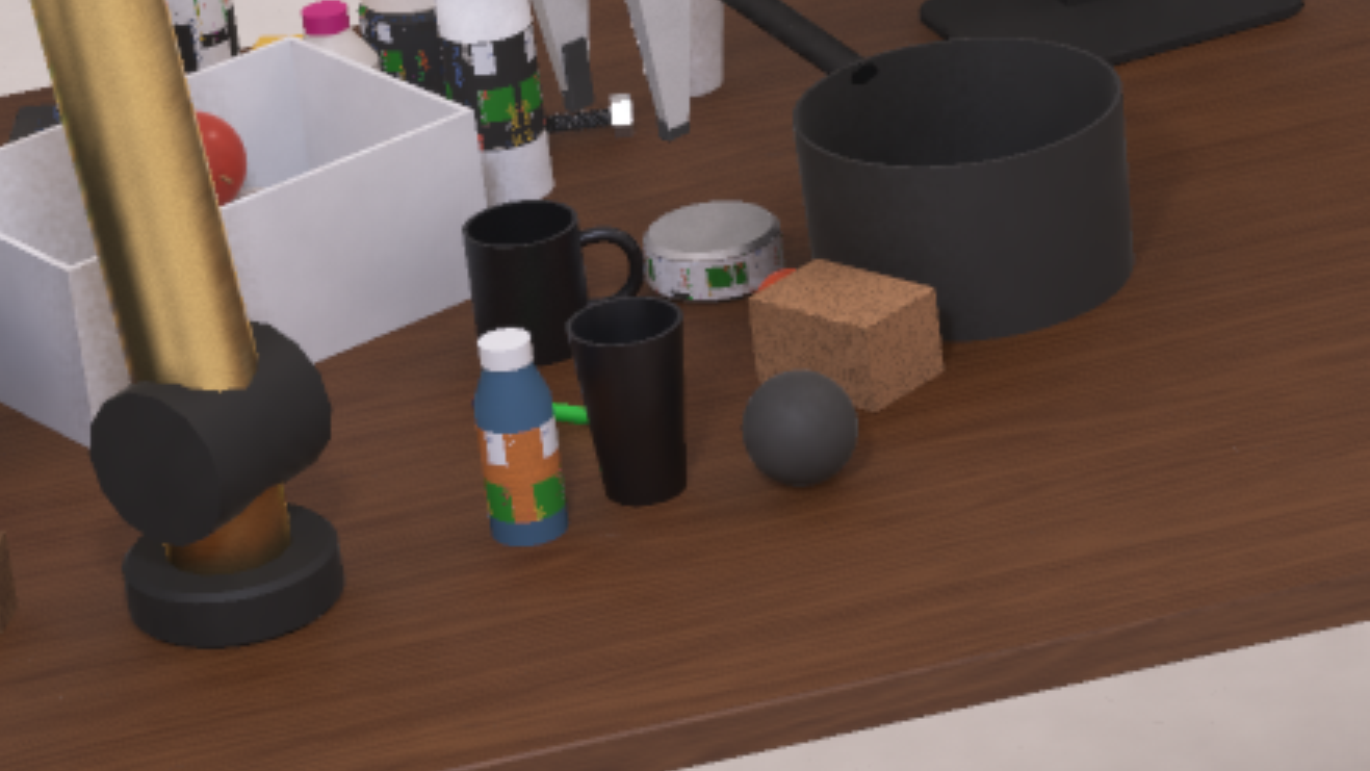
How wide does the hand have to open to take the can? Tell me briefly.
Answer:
Roughly 8 centimetres.
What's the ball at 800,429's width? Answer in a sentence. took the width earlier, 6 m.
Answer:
It looks closer to 6 centimetres, so I'd double-check that 6 m.
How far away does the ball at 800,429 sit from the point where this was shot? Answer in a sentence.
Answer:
It's roughly 373 centimetres from the lens.
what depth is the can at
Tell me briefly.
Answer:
Depth: 401 centimetres.
